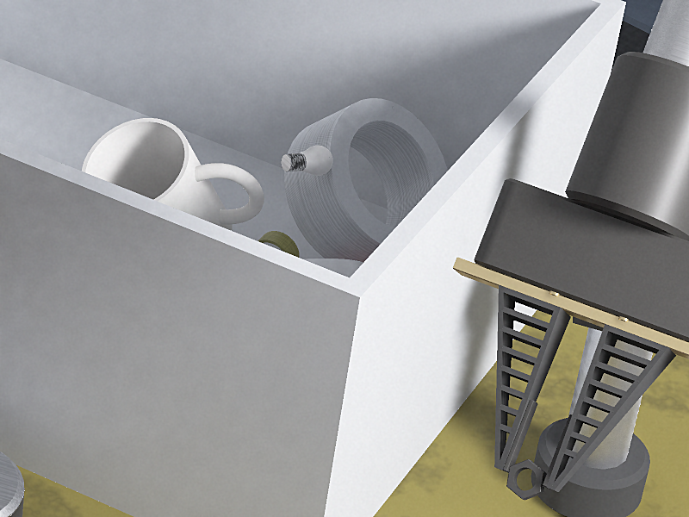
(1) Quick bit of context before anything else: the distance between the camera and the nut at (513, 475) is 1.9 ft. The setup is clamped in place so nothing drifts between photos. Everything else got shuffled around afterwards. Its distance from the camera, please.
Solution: 1.9 ft, as you mentioned.
